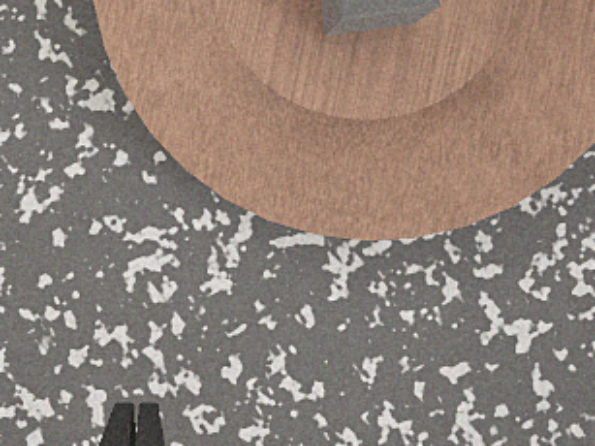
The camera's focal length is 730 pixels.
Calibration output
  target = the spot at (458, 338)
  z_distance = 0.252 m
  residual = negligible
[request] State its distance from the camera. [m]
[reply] 0.252
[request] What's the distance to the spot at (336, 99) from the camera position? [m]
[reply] 0.236
